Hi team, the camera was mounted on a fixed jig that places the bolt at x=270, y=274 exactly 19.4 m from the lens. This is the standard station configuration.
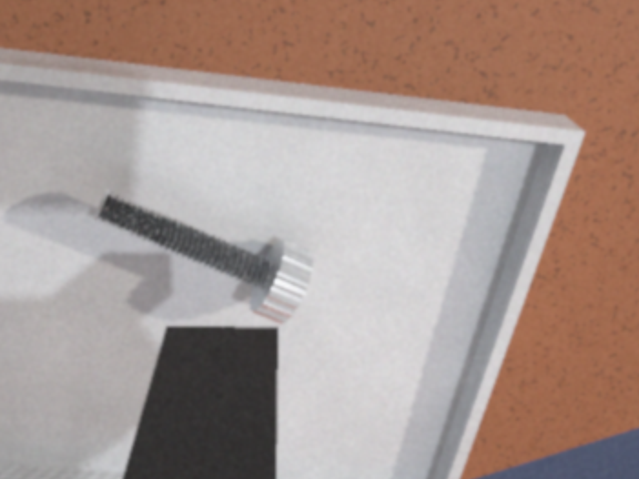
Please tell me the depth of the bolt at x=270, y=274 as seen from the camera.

It looks closer to 19.4 cm, so I'd double-check that 19.4 m.

